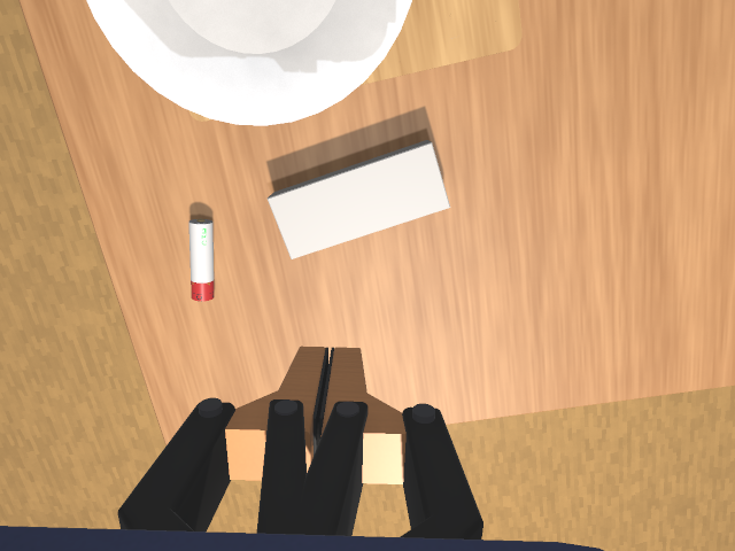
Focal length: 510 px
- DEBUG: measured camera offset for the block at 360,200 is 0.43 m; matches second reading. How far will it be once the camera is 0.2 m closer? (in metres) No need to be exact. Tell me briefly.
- That would be 0.23 m.
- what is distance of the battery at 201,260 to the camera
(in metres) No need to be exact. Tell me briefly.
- Depth: 0.46 m.
